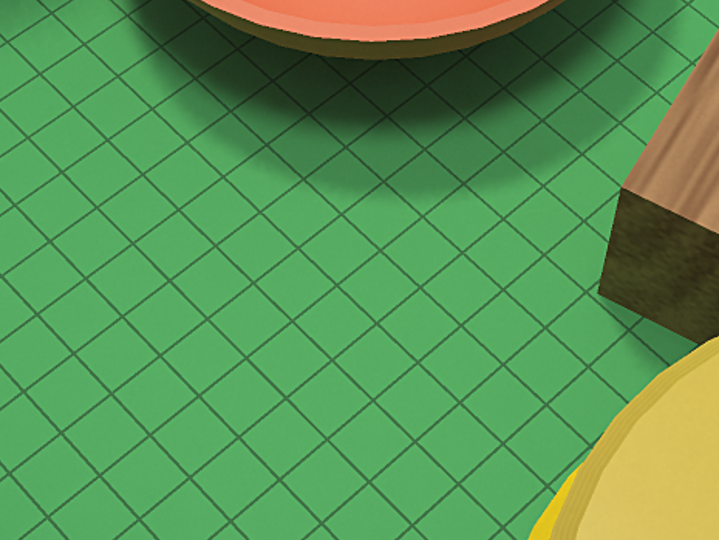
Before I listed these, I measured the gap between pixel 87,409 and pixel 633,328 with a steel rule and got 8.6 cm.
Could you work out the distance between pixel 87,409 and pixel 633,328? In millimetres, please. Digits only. 86
